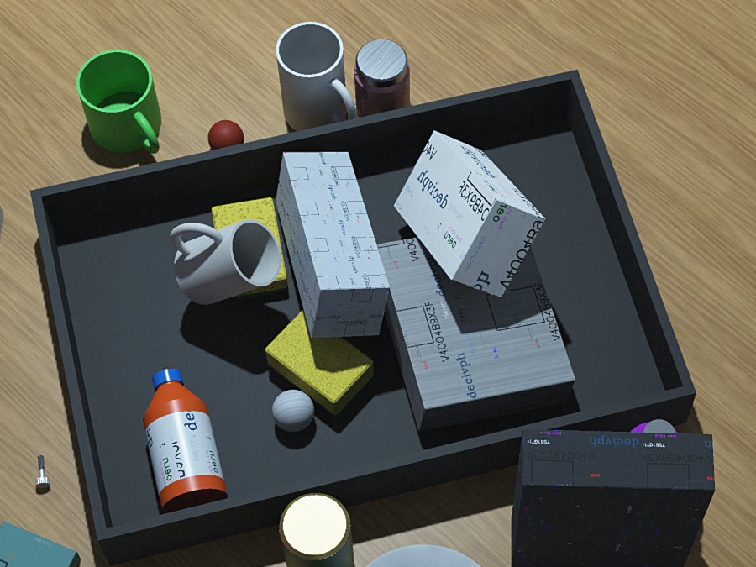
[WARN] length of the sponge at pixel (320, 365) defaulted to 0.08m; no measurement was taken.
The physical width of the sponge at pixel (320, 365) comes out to 0.07m.
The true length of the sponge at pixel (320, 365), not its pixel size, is 0.1m.
